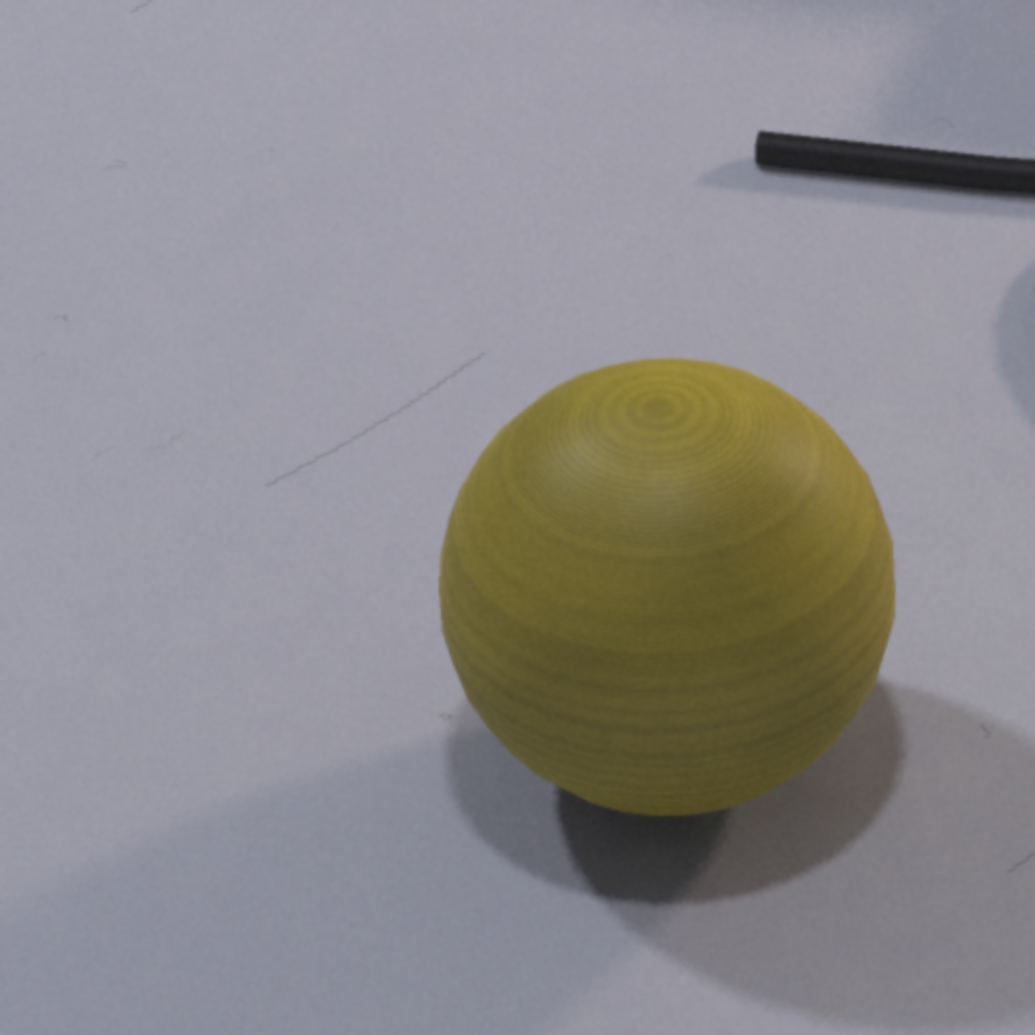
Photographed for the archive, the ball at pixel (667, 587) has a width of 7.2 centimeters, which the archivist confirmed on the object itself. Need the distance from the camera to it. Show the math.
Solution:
Actual span ≈ 7.2 cm (as stated)
Endpoints: (439, 586), (894, 586)
Span in the image = 894 - 439 = 455 px
Focal length ≈ 6620 px
Distance = focal length × actual span / span in the image = 6620 × 7.2 / 455 = 104.8 cm
